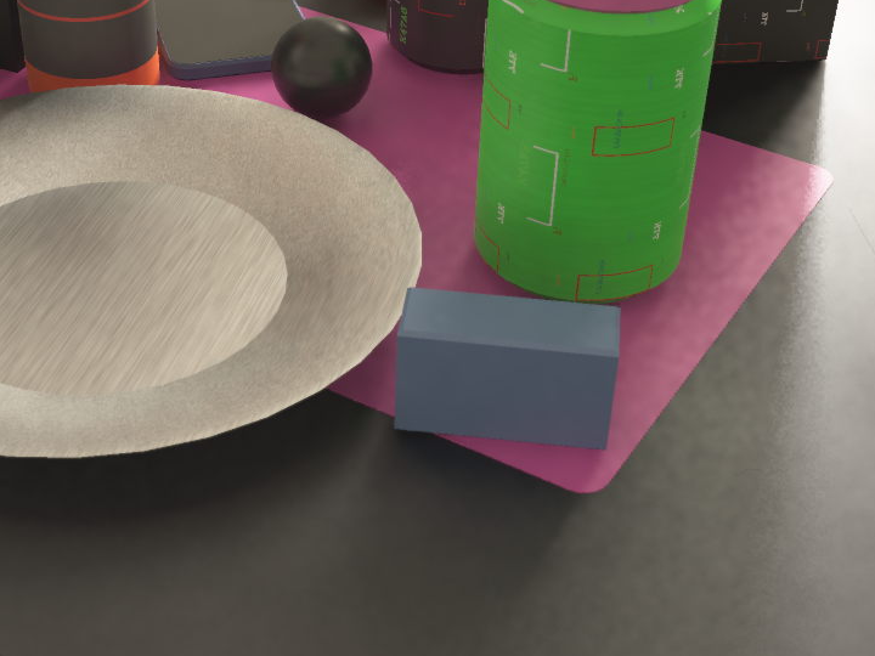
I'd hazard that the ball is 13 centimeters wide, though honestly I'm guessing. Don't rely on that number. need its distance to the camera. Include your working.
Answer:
Real size ≈ 4.1 cm
Opposite edges: (271, 67), (371, 67)
Size in the image = 371 - 271 = 100 px
Focal length ≈ 1580 px
Depth = focal length * real size / size in the image = 1580 * 4.1 / 100 = 64.8 cm
